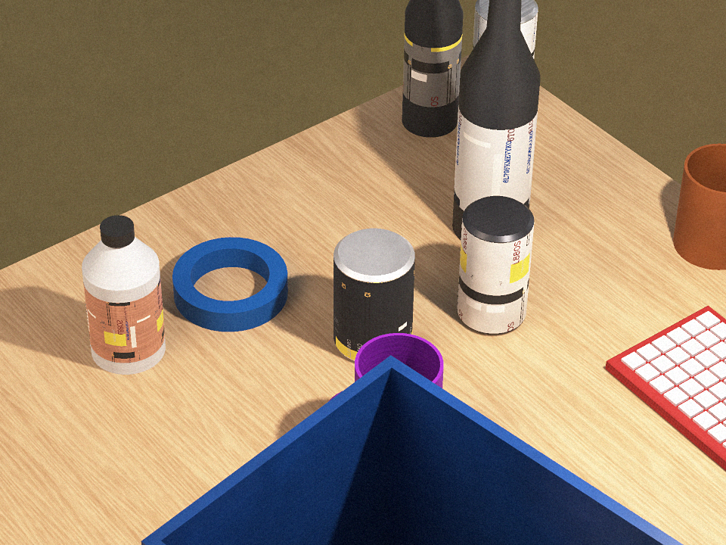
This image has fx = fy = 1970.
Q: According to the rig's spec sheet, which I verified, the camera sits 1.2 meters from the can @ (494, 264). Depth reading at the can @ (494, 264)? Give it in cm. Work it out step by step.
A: Depth = 120.0 cm (from the question)
Answer: 120.0 cm
